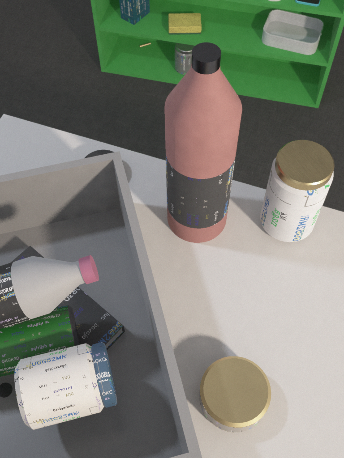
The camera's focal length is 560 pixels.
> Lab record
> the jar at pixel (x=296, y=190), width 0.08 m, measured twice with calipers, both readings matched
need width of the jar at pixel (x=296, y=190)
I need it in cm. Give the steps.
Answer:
Actual size = 8.0 cm (your figure)
No estimate is needed, so the answer is 8.0 cm.
